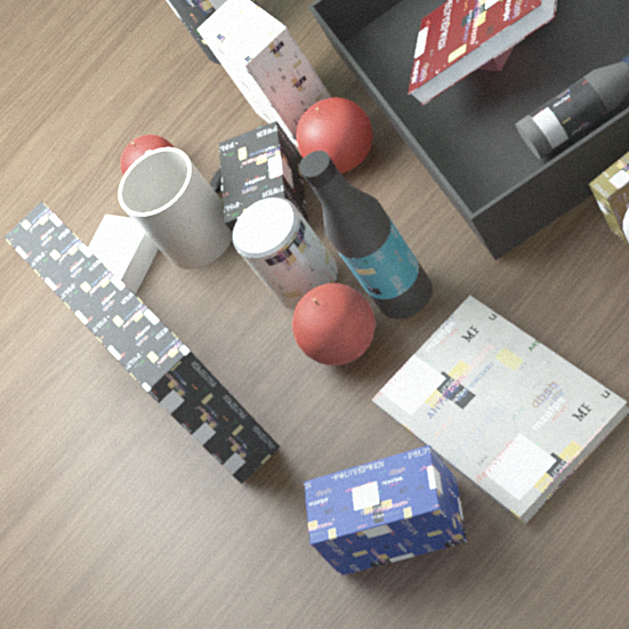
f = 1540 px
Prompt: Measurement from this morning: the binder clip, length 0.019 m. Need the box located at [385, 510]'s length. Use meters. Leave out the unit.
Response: 0.14

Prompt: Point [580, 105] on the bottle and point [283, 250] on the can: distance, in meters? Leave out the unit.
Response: 0.33

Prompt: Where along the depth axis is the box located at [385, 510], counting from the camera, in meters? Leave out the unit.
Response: 1.38

